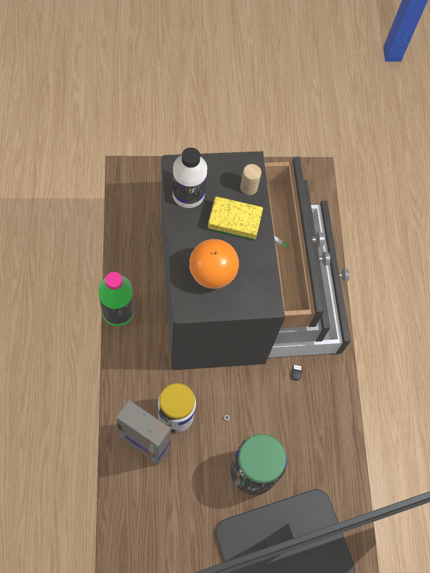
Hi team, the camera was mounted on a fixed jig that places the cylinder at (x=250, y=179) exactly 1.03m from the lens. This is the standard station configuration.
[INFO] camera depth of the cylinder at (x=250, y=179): 1.03m.
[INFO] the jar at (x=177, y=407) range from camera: 1.06m.
